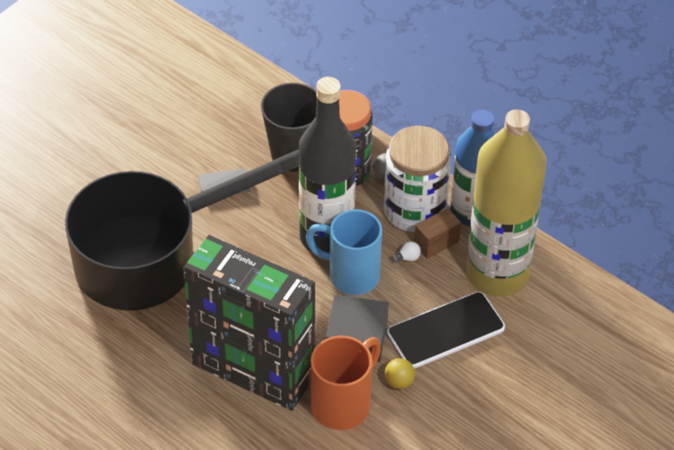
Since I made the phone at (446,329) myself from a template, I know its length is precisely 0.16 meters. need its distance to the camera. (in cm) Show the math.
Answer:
Actual span = 16.0 cm (as stated)
Edge pixels: (396, 349), (494, 309)
Span in the image = √((494 − 396)² + (349 − 309)²) = 106 px
Focal length ≈ 1850 px
Depth = focal length × actual span ÷ span in the image = 1850 × 16.0 ÷ 106 = 279.2 cm
